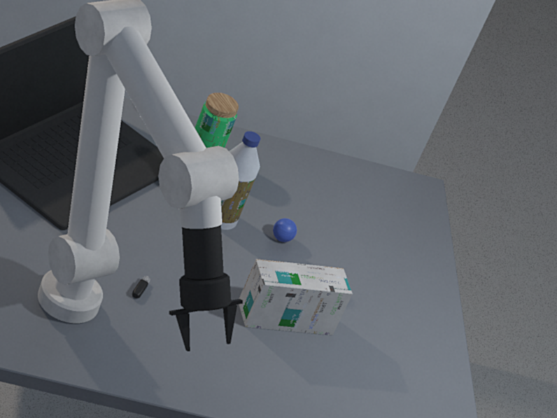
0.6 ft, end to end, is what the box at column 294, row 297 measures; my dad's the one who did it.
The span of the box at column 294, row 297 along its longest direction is 0.6 ft.
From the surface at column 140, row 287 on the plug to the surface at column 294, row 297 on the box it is 0.9 ft.
